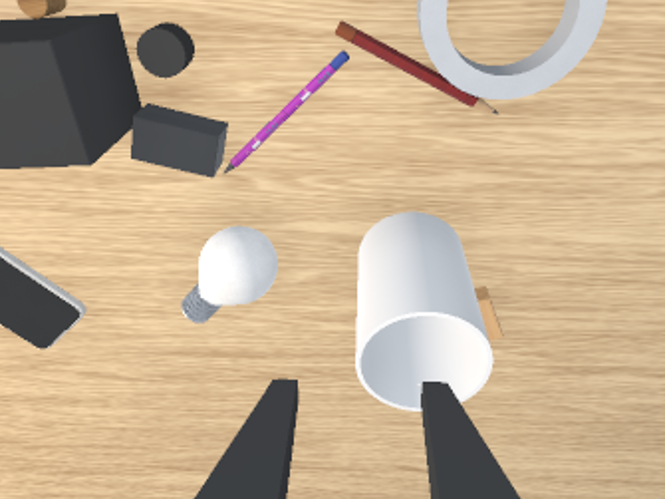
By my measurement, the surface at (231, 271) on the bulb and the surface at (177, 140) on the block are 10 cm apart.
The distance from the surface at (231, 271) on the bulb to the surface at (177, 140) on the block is 10 cm.
